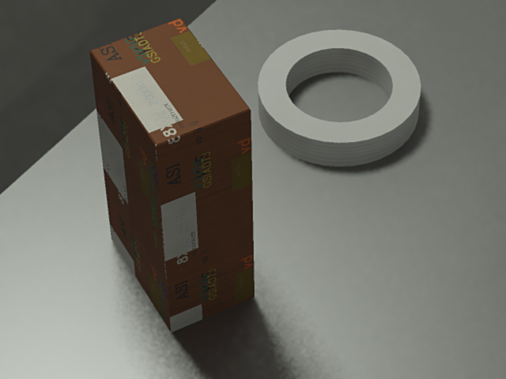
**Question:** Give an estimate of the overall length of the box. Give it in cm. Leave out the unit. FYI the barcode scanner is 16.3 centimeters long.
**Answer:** 19.5

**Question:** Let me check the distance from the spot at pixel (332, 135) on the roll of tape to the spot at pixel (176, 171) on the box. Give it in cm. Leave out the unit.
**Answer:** 21.4

